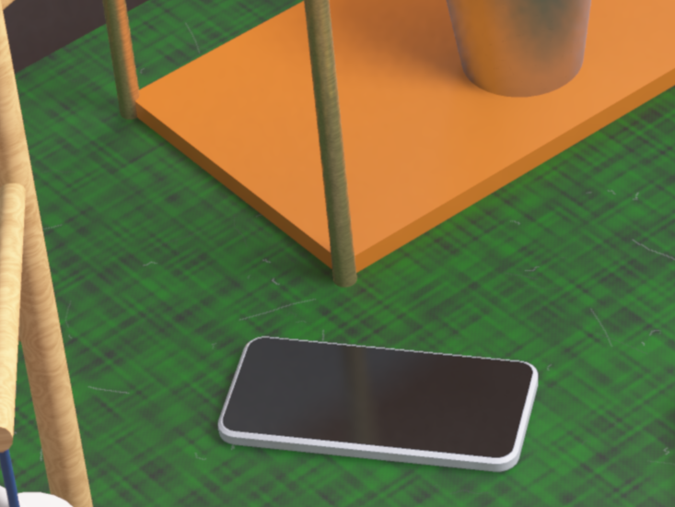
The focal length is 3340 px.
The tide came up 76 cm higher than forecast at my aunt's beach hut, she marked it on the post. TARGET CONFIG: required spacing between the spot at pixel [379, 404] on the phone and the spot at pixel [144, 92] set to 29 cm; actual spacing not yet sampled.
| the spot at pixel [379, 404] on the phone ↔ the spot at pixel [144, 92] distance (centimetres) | 27 |
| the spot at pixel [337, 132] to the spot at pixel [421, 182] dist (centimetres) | 11 |
